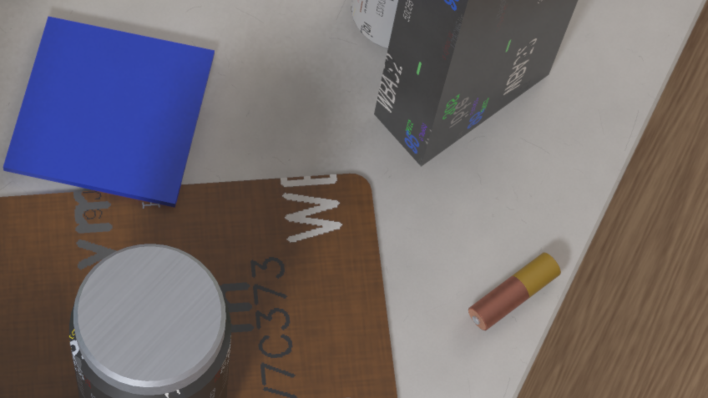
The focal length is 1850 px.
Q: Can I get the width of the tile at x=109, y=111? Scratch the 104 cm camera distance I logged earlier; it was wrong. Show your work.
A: Distance ≈ 97.4 cm
Opposite edges: (25, 92), (194, 129)
Size in the image = √((194 − 25)² + (129 − 92)²) = 173 px
Actual size = distance × size in the image ÷ focal length = 97.4 × 173 ÷ 1850 = 9.1 cm
